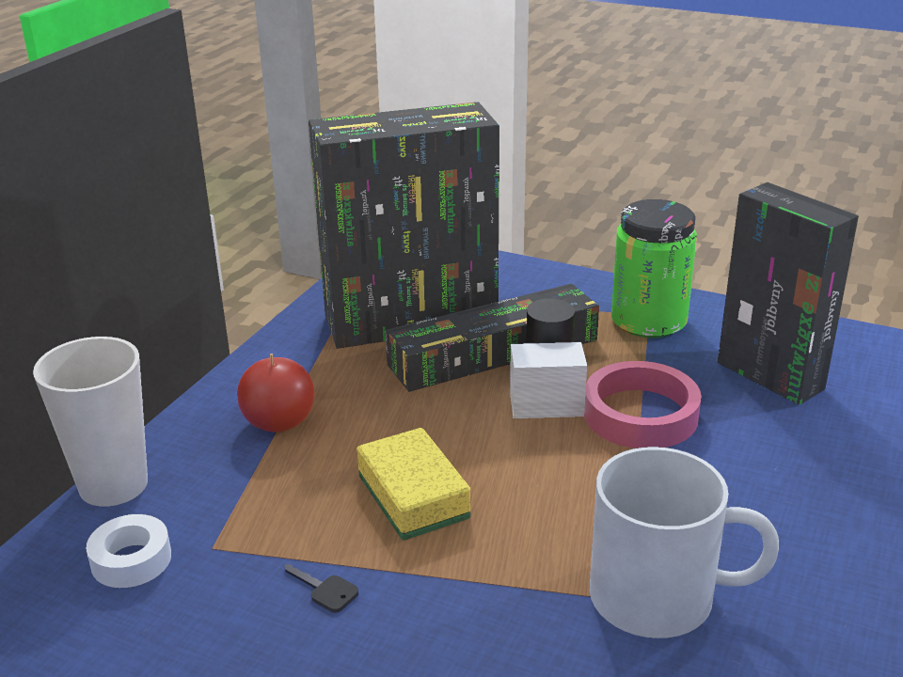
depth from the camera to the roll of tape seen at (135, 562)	77 cm
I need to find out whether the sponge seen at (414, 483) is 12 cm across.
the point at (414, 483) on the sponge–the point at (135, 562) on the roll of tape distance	20 cm
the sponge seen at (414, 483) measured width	6 cm
